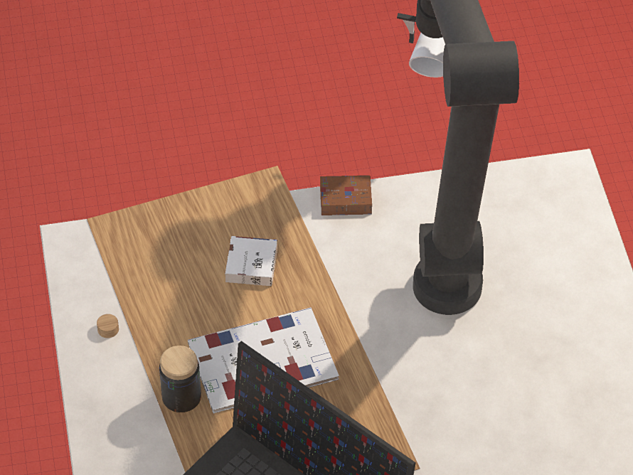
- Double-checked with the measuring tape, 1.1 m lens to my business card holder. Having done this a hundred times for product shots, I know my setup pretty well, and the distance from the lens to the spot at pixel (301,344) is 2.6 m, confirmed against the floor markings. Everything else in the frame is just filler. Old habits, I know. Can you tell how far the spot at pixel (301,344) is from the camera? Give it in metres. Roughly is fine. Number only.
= 2.6
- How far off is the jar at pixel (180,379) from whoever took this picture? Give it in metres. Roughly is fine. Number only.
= 2.5
